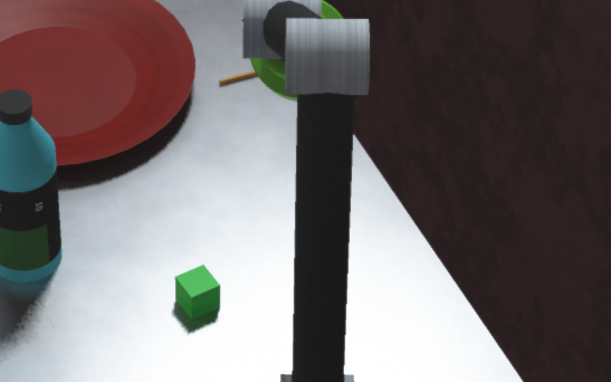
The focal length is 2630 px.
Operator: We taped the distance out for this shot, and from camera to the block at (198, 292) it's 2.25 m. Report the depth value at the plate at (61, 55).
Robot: 2.5 m.
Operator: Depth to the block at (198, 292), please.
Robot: 2.25 m.
